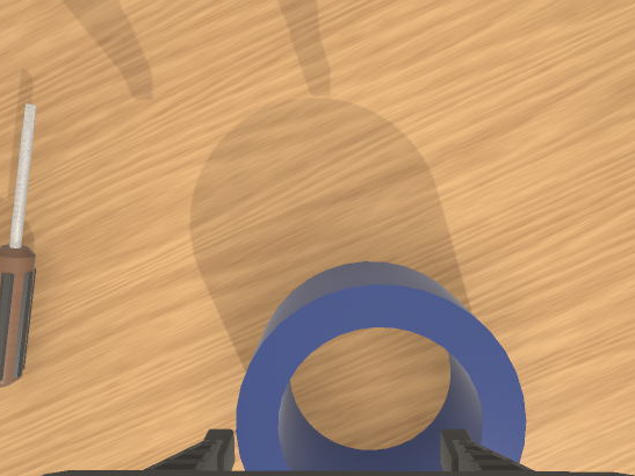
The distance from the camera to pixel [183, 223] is 21.9 centimetres.
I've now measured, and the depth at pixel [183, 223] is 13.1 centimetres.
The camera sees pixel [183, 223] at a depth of 13.1 centimetres.
